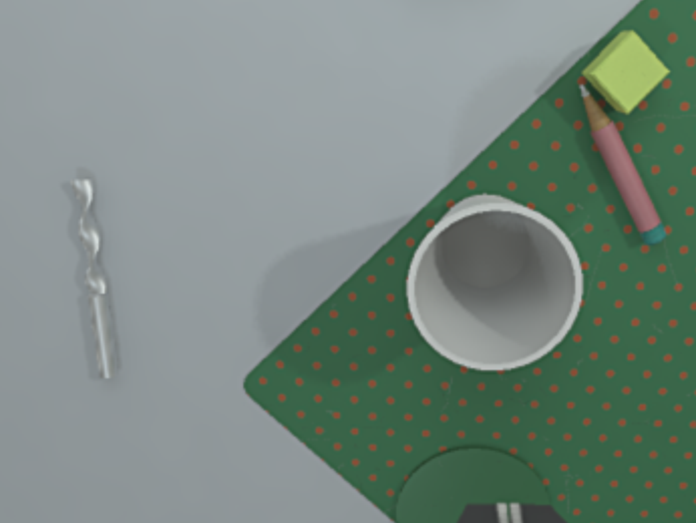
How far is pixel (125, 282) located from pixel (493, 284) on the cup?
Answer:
Approximately 20cm.
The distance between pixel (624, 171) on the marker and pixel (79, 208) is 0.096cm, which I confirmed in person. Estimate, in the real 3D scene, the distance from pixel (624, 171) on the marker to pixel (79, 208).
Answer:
Roughly 28.1cm. The 0.096cm figure must have the wrong number or unit.
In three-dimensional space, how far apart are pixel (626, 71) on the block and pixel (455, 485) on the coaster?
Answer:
Approximately 24.6cm.
